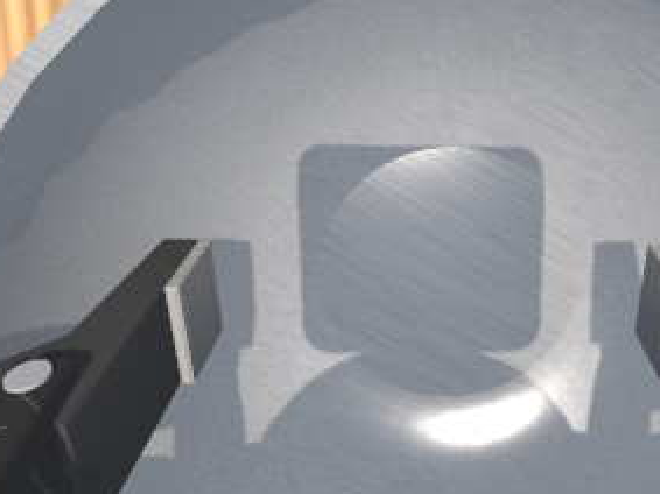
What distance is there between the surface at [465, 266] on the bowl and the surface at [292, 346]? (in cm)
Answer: 4.1 cm
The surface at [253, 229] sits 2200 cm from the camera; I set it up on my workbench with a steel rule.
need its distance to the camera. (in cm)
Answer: That 2200 cm doesn't fit this picture. I'd estimate 12.5 cm.
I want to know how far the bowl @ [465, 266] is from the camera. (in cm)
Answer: 12.7 cm
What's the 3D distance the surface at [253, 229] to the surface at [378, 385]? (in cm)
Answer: 4.6 cm
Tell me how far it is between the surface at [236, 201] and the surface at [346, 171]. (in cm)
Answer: 2.3 cm
